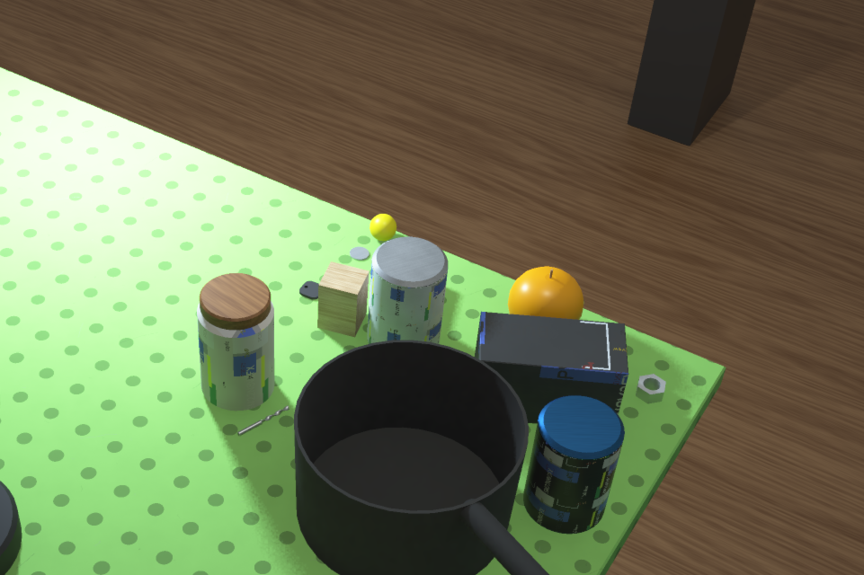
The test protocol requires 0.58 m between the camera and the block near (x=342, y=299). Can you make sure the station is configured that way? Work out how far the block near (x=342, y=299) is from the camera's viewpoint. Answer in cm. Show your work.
Actual size: about 5.0 cm
Opposite edges: (318, 293), (366, 305)
Size in the image = sqrt((366 - 318)^2 + (305 - 293)^2) = 49 px
Focal length: about 1380 px
Distance = focal length * actual size / size in the image = 1380 * 5.0 / 49 = 140.8 cm
